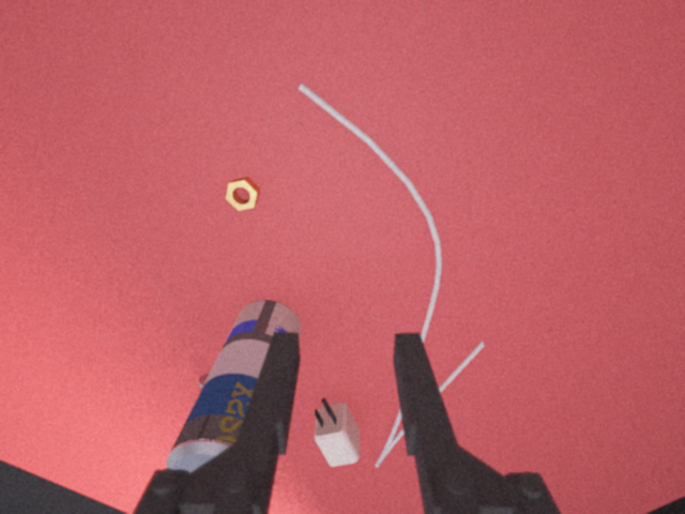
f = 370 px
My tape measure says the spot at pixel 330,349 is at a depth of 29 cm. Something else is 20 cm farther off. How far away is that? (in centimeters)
49 cm

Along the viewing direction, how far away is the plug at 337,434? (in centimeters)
28.8 cm

